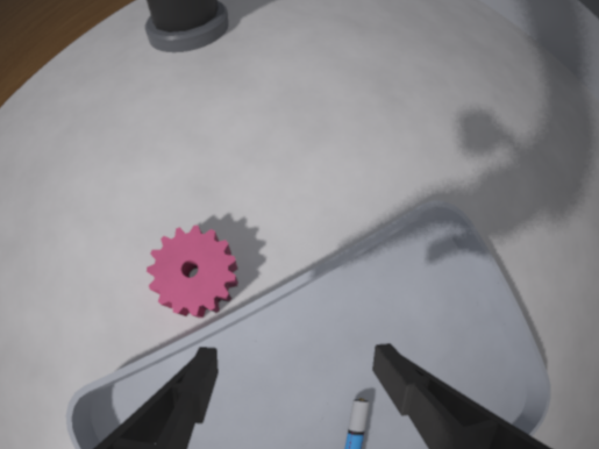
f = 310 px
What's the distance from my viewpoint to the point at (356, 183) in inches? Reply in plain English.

It's roughly 9 inches from the lens.

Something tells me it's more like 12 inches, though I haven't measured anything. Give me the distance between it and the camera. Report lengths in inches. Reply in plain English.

It's roughly 9 inches from the lens.

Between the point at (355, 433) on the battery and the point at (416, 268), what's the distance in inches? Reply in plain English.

They're about 5 inches apart.

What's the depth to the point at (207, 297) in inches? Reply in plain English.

7 inches or so.

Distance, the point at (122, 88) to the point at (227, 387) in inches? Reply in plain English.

Just about 11 inches.

